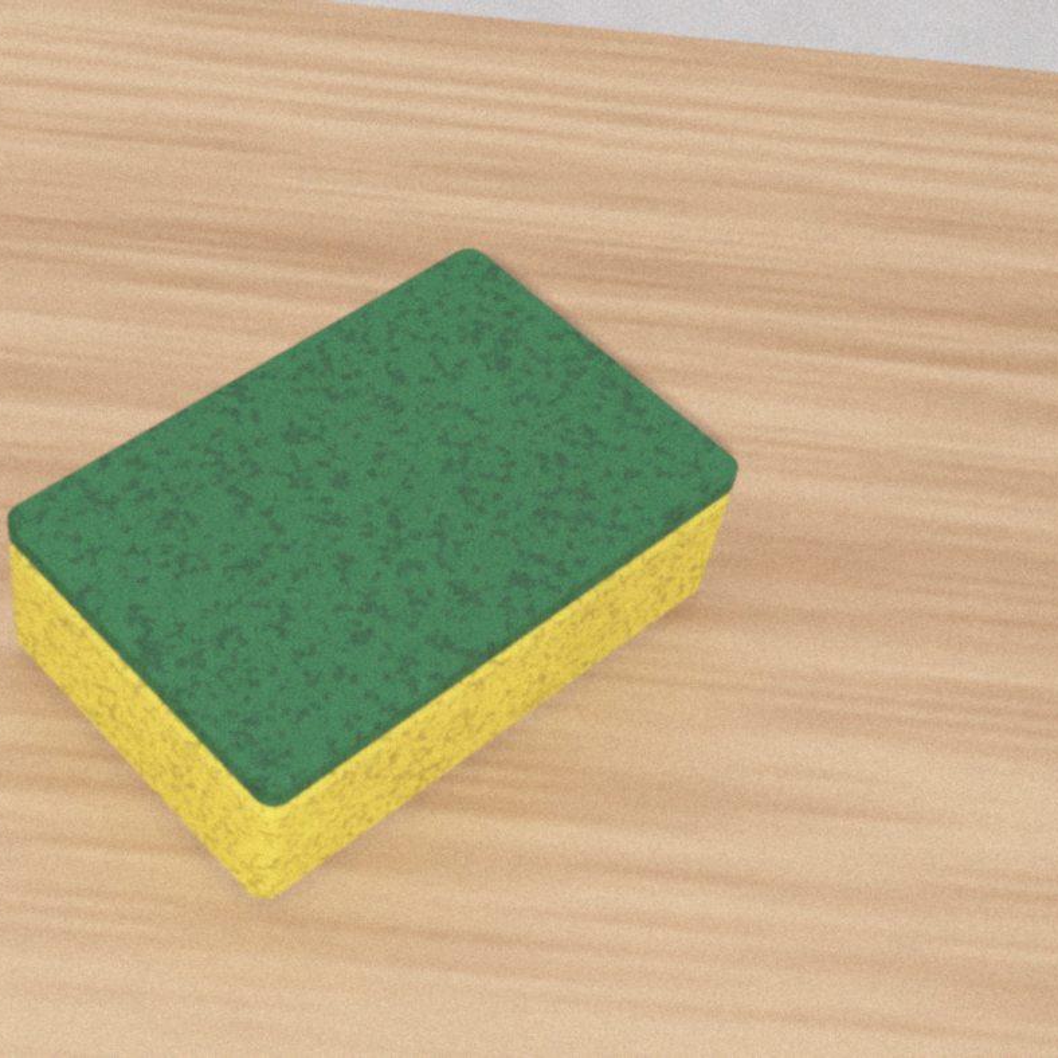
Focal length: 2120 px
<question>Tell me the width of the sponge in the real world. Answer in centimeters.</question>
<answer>My estimate is 7.1 cm.</answer>
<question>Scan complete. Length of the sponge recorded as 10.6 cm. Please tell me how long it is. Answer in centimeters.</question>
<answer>10.6 cm.</answer>
